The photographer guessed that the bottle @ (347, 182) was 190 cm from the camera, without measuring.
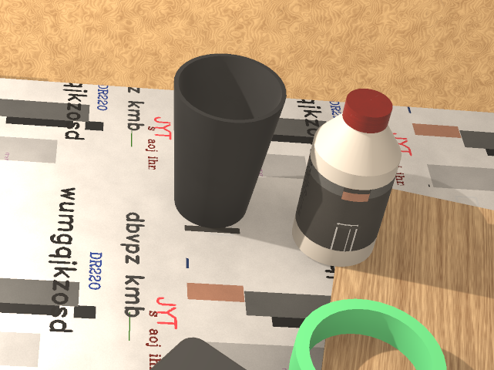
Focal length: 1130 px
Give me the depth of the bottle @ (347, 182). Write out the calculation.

Real size ~ 5.6 cm
Edge pixels: (308, 164), (390, 189)
Size in pixels = sqrt((390 - 308)**2 + (189 - 164)**2) = 86 px
Depth = focal length * real size / size in pixels = 1130 * 5.6 / 86 = 73.6 cm
